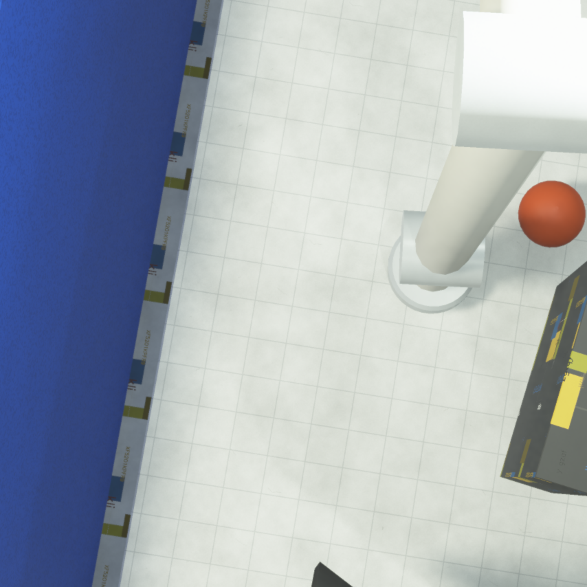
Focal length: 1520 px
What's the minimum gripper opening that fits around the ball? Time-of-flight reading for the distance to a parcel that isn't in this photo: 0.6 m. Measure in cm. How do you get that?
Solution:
Depth ≈ 148.5 cm
Opposite edges: (518, 213), (585, 213)
Size in the image = 585 − 518 = 67 px
True size = depth × size in the image / focal length = 148.5 × 67 / 1520 = 6.5 cm
